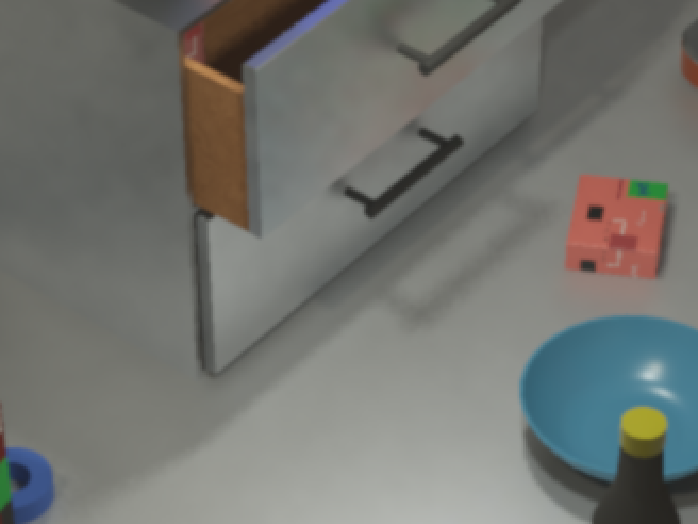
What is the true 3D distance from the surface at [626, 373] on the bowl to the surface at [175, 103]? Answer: 0.42 m
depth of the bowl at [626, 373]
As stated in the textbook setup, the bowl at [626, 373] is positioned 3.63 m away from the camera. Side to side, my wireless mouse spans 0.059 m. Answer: 3.63 m
